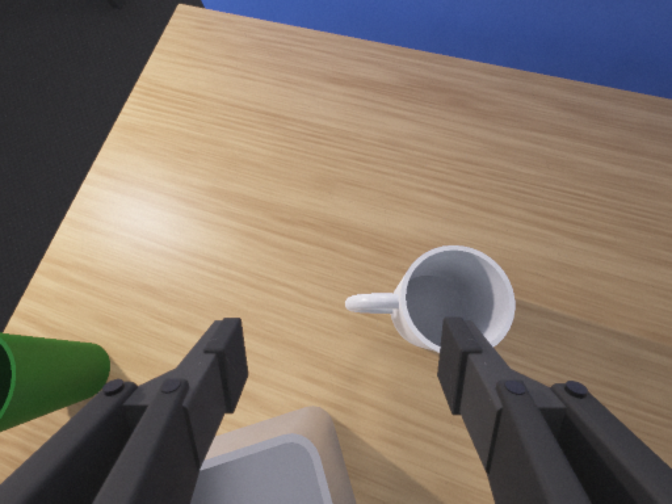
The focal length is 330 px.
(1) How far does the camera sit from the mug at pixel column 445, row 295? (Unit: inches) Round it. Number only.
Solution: 11
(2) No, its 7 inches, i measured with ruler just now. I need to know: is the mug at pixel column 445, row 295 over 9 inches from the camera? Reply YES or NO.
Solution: NO
